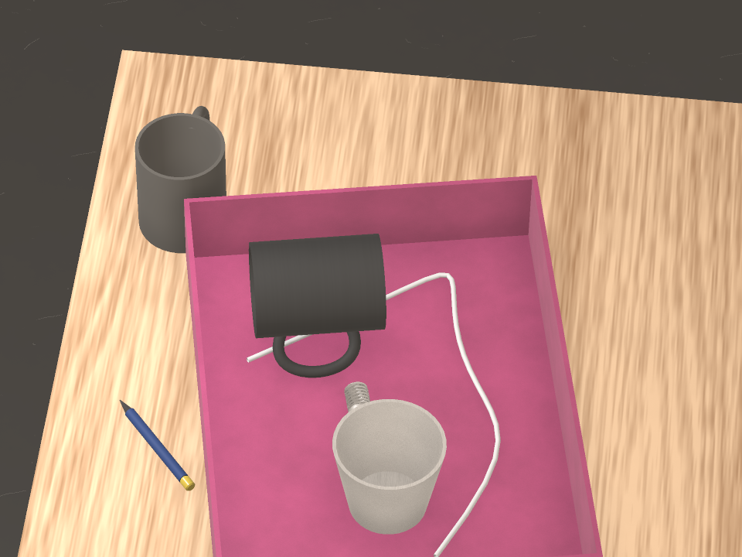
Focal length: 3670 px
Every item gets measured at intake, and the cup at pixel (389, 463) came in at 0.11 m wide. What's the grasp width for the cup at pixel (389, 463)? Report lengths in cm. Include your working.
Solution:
True span ≈ 11.0 cm (given)
There's nothing to calculate: the width is 11.0 cm.
